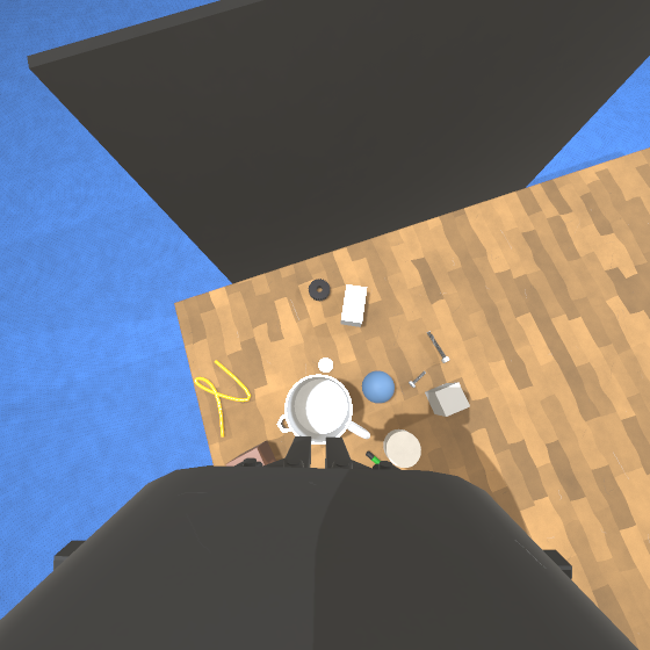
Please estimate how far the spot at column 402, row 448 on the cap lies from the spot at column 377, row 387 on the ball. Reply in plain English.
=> 9.7 cm
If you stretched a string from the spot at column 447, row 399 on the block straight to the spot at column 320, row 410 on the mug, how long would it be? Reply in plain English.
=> Around 19 cm, point to point.
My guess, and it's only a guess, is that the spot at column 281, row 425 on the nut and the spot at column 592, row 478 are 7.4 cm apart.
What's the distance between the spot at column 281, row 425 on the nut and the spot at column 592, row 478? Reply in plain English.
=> Estimated: 47.4 cm.
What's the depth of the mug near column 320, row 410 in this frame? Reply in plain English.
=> Maybe 49.6 cm.
